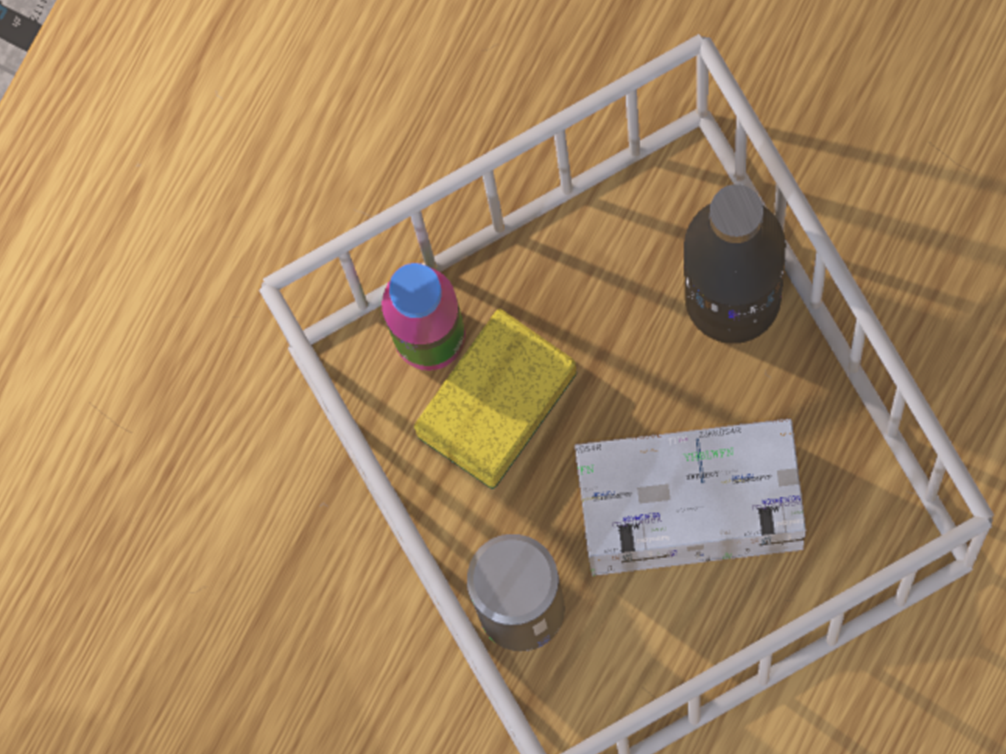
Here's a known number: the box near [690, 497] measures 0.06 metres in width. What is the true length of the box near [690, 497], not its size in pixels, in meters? 0.1
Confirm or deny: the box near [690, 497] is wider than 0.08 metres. no
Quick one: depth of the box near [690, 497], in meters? 1.87
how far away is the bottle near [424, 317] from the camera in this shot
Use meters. 1.85
